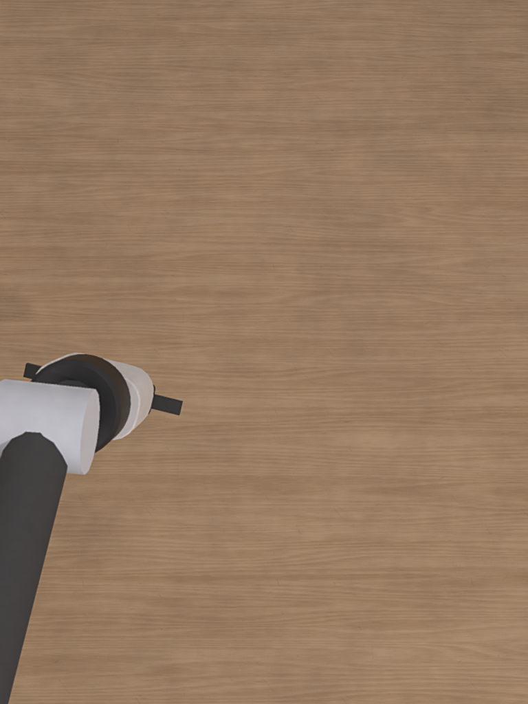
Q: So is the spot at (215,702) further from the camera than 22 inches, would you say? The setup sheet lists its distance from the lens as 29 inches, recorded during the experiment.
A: yes
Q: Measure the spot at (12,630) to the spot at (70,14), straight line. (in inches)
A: 29
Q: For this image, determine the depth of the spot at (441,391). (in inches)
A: 33.9
